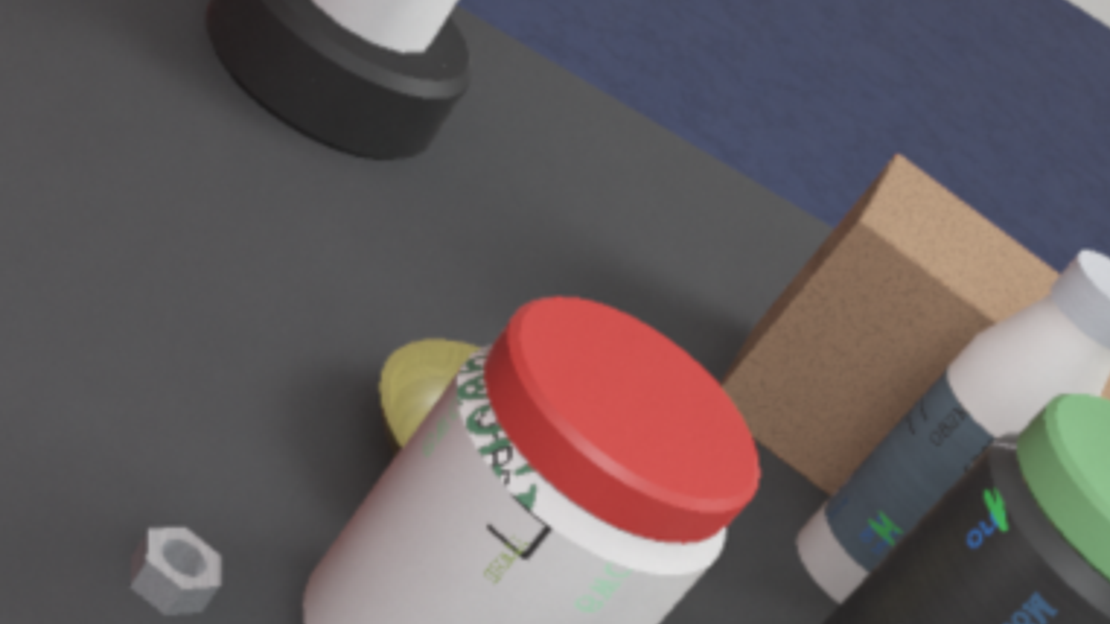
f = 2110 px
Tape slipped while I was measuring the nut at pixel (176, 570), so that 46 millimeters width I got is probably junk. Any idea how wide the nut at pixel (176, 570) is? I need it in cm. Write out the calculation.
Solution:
Depth ≈ 51.3 cm
Edges: (132, 571), (217, 571)
Apparent size = 217 - 132 = 85 px
Actual size = depth * apparent size / focal length = 51.3 * 85 / 2110 = 2.1 cm
